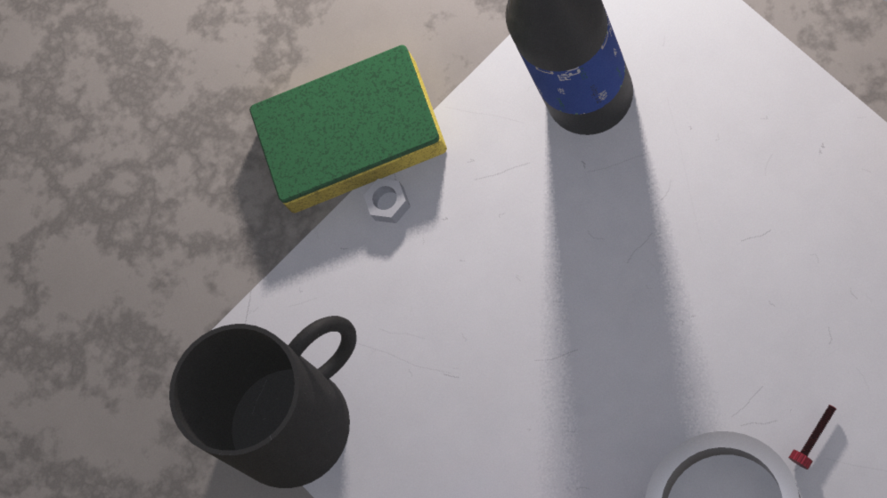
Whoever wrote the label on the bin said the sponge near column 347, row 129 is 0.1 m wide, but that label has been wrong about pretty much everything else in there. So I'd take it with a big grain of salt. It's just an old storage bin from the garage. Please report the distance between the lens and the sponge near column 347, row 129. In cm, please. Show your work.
True size ≈ 8.0 cm
Edge pixels: (325, 76), (368, 183)
Size in pixels = sqrt((368 - 325)^2 + (183 - 76)^2) = 115 px
Focal length ≈ 2020 px
Distance = focal length * true size / size in pixels = 2020 * 8.0 / 115 = 140.5 cm
